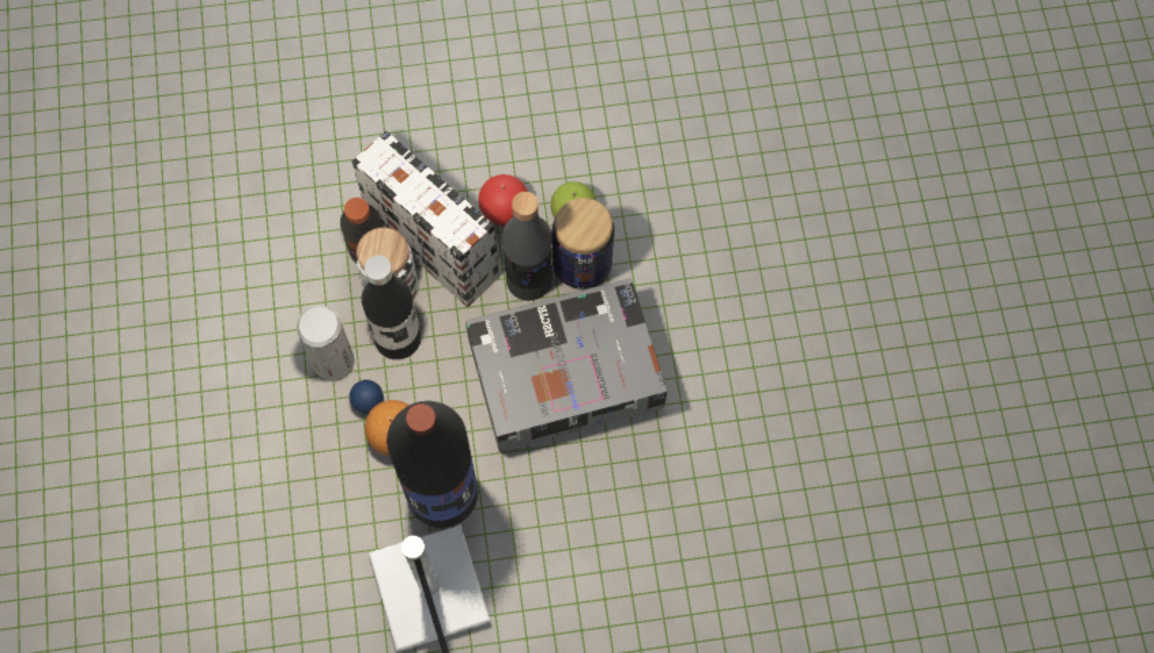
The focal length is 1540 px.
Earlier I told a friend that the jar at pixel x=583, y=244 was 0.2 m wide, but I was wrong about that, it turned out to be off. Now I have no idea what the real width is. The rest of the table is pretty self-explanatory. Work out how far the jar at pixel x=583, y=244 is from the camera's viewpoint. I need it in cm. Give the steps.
Actual size: about 7.4 cm
Endpoints: (553, 243), (613, 243)
Apparent size = 613 - 553 = 60 px
Depth = focal length * actual size / apparent size = 1540 * 7.4 / 60 = 189.9 cm
